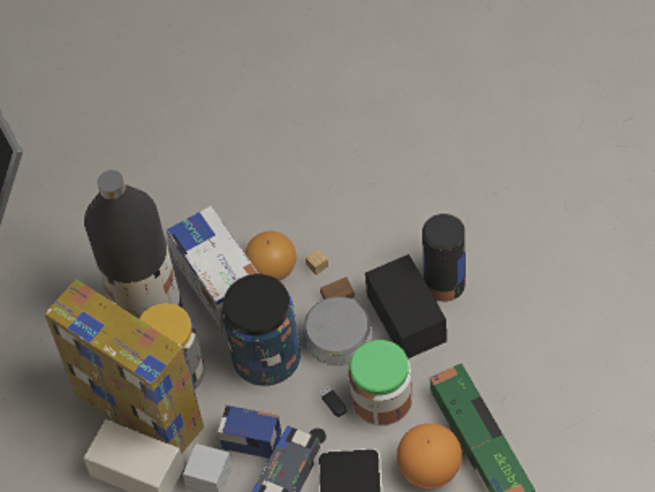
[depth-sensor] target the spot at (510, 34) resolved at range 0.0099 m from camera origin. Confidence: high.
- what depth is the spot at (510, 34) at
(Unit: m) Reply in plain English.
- I think there's been a mix-up: it looks like 2.69 m, not 0.0099 m.
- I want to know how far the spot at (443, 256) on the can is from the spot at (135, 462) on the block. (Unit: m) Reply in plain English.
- ~0.45 m
